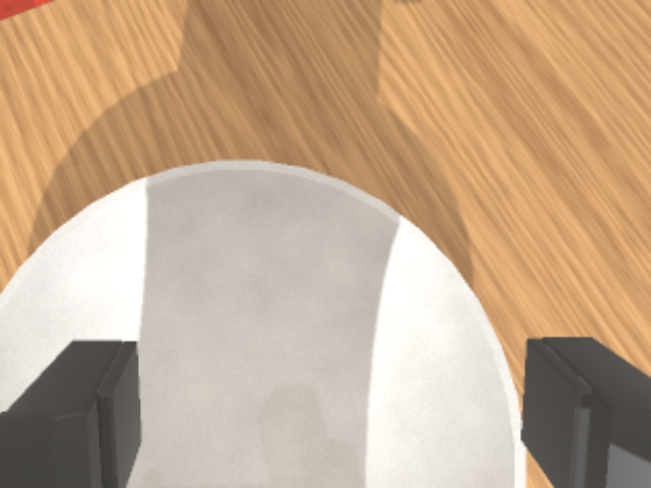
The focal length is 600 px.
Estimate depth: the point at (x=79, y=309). It's roughly 17.9 cm from the lens.
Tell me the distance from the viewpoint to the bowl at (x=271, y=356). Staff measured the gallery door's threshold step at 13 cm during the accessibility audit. Around 19.9 cm.
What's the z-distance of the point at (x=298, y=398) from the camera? About 19.7 cm.
